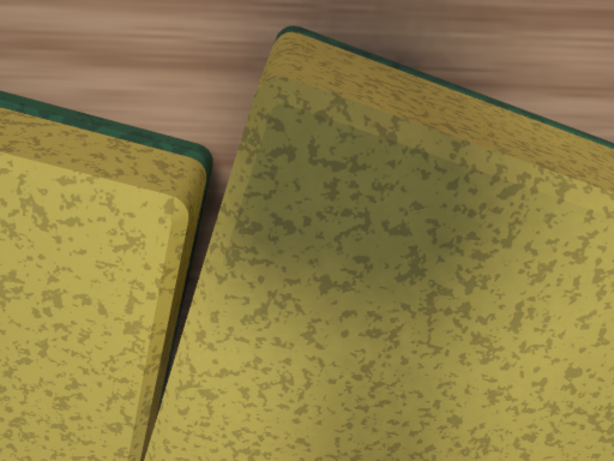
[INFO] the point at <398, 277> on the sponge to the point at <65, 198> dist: 46mm
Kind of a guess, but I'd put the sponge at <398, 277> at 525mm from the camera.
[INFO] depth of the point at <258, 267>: 60mm
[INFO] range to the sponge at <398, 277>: 61mm
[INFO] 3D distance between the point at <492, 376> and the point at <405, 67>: 49mm
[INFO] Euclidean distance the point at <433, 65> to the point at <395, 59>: 7mm
